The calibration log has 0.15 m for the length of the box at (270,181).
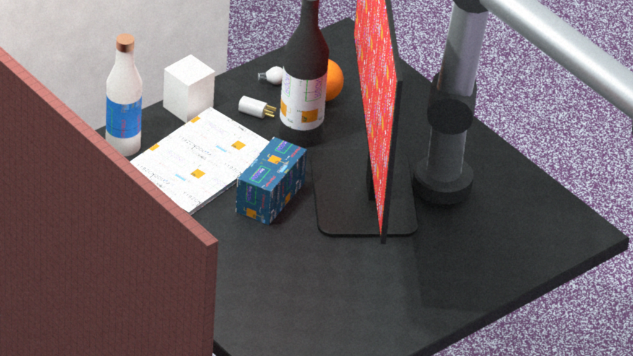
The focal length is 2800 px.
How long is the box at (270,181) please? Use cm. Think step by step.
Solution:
Physical span ≈ 15.0 cm (your figure)
Answer: 15.0 cm
